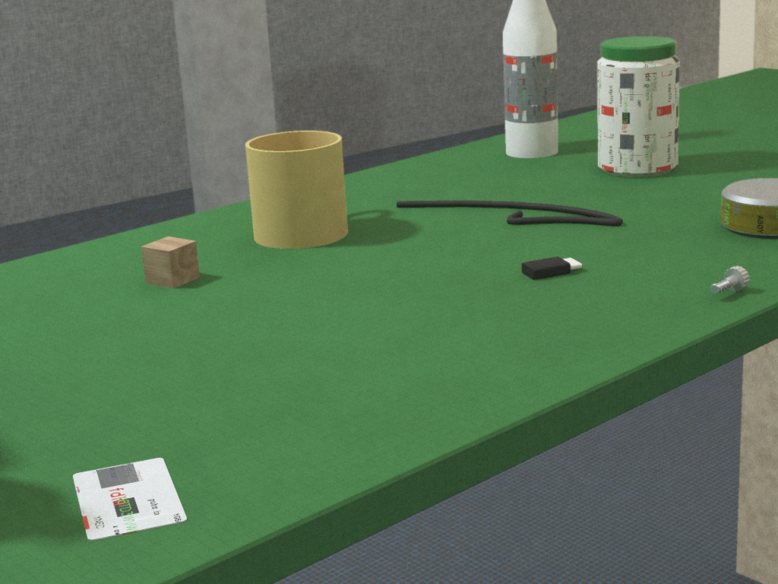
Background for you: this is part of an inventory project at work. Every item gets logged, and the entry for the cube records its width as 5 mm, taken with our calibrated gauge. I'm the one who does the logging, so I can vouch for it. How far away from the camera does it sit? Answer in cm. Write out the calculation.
5 mm can't be right, so I'll go by the picture.
Real span ≈ 4.6 cm
Edges: (144, 265), (197, 259)
Span in the image = sqrt((197 - 144)^2 + (265 - 259)^2) = 53 px
Focal length ≈ 1320 px
Distance from the camera = focal length * real span / span in the image = 1320 * 4.6 / 53 = 114.6 cm
